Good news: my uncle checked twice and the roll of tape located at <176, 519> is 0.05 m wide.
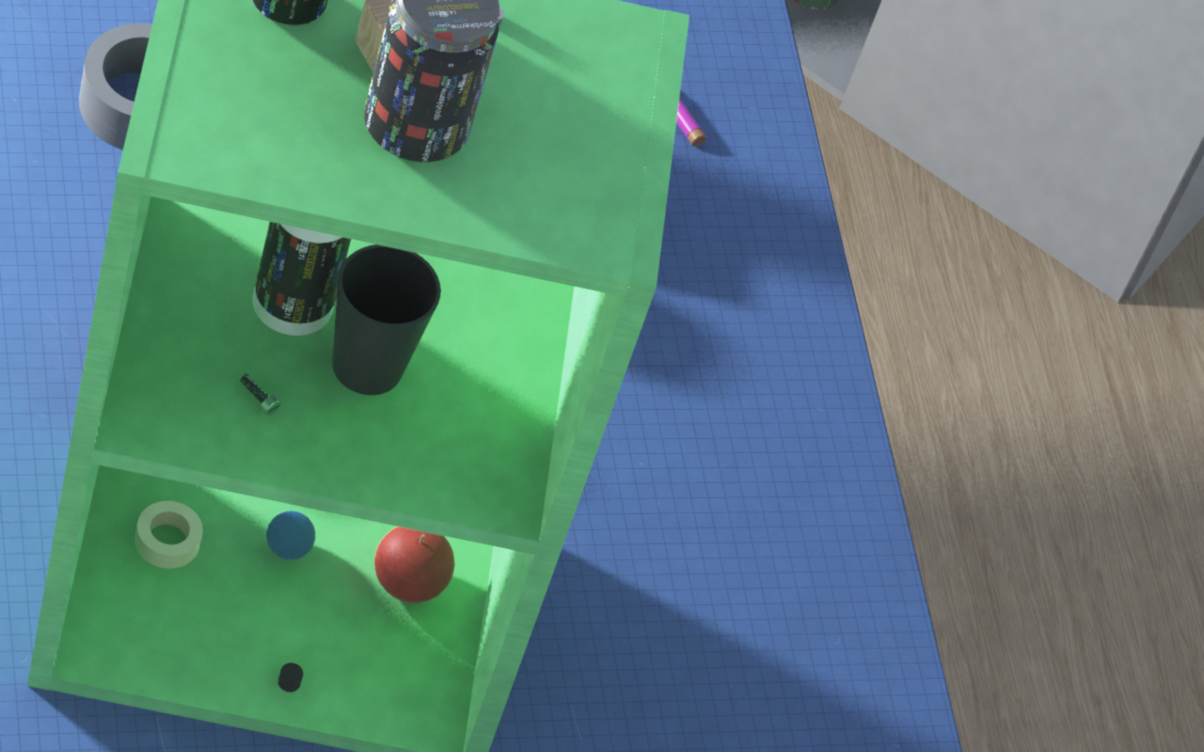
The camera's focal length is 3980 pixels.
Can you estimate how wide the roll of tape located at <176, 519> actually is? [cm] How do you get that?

Real size = 5.0 cm, as given
Answer: 5.0 cm
